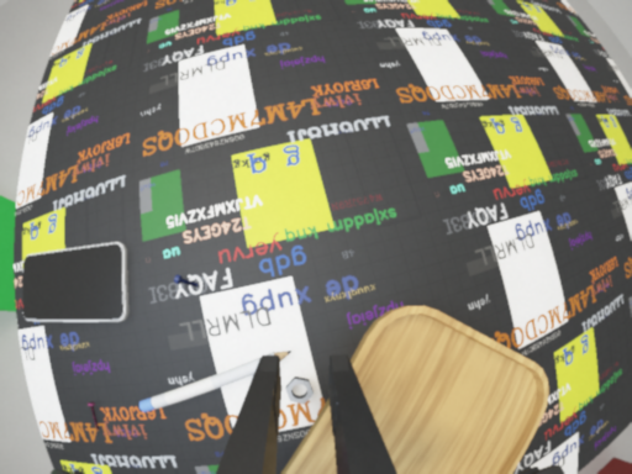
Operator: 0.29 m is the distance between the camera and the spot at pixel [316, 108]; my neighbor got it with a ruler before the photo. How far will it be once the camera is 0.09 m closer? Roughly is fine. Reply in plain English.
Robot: It works out to 0.2 m.
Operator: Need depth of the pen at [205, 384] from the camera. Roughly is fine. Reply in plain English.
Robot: The distance from the camera to the pen at [205, 384] is 0.22 m.
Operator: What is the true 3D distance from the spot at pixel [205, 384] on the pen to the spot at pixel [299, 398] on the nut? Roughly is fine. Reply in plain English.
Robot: Taking depth into account, the spot at pixel [205, 384] on the pen and the spot at pixel [299, 398] on the nut are 0.08 m apart.
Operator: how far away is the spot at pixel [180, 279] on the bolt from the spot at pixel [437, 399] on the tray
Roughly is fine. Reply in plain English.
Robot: From the spot at pixel [437, 399] on the tray to the spot at pixel [180, 279] on the bolt it is 0.24 m.
